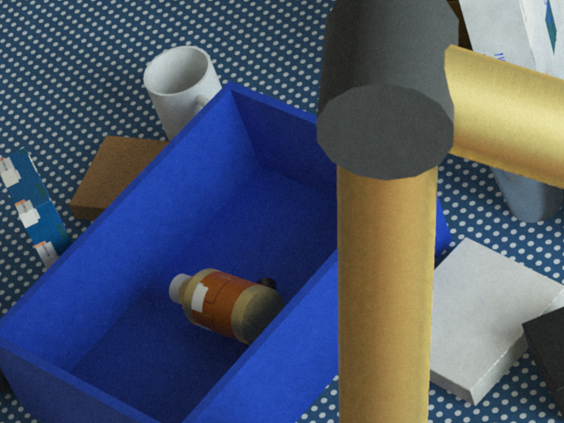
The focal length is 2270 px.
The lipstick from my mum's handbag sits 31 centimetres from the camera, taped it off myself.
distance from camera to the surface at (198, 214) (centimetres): 236
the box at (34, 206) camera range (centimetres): 223
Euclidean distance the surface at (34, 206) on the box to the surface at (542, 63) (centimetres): 52
